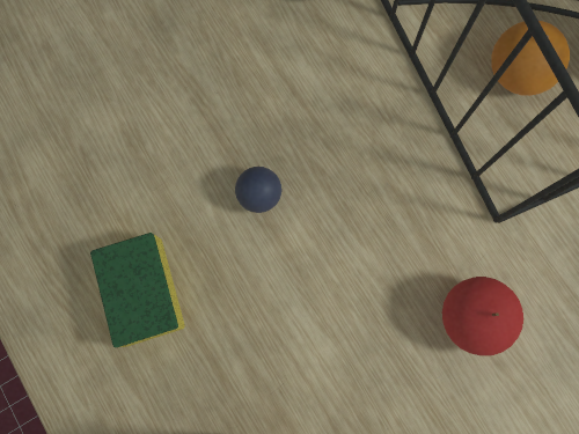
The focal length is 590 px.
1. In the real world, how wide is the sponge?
6 cm
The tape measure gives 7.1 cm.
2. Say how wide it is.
7.1 cm
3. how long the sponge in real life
10.3 cm
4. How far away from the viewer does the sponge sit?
60.1 cm
